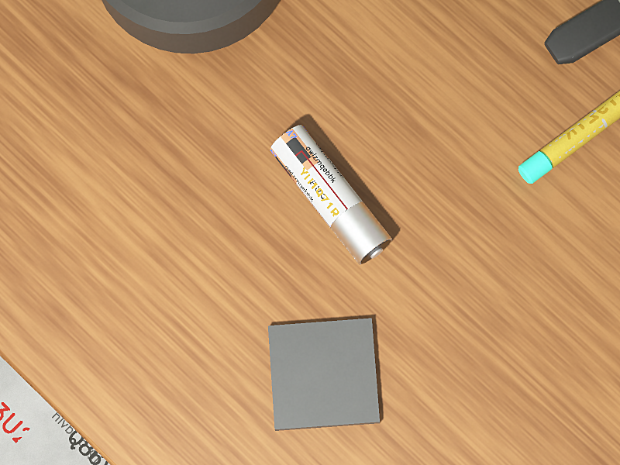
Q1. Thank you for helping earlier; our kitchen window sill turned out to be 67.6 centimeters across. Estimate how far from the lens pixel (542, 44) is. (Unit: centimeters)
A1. 81.2 cm

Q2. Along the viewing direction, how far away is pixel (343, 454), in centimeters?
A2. 77.5 cm

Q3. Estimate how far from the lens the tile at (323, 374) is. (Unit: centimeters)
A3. 77.7 cm

